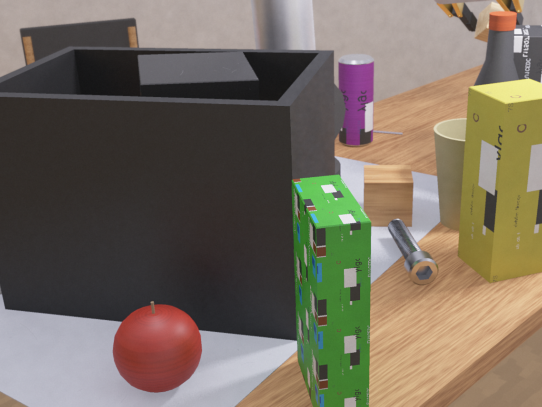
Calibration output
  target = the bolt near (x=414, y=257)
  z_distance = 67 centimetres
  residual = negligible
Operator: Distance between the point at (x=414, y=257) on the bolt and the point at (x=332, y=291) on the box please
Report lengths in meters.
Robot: 0.223 m
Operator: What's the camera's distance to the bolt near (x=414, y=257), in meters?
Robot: 0.67 m
